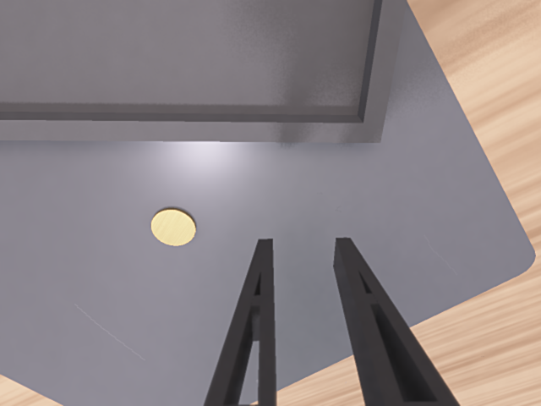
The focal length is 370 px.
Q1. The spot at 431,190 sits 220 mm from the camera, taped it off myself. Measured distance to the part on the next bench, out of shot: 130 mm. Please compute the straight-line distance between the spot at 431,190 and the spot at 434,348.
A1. 155 mm

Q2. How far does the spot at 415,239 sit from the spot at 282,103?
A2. 127 mm

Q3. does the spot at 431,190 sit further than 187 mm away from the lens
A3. yep

